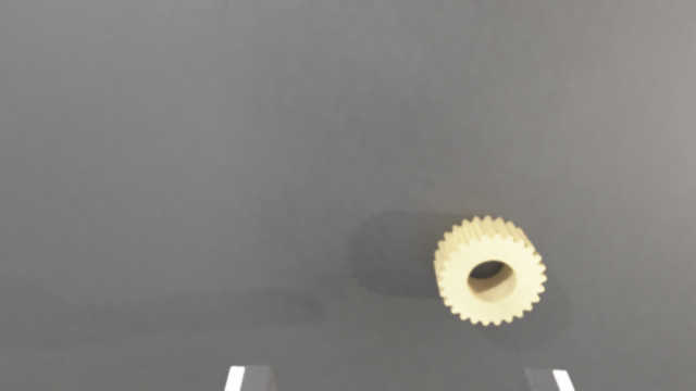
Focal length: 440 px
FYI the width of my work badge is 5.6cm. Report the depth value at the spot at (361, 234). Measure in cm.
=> approximately 12.8 cm
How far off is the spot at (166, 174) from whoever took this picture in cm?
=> approximately 12.6 cm
